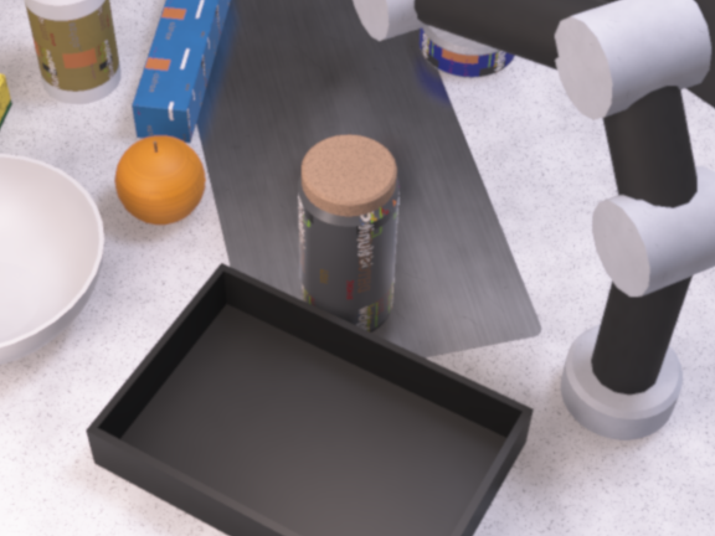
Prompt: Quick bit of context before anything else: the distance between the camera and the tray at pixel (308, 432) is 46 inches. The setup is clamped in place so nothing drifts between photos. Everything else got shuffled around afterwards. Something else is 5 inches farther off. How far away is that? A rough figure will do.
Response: 51 inches

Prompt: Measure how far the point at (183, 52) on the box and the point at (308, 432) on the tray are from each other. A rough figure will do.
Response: 18 inches

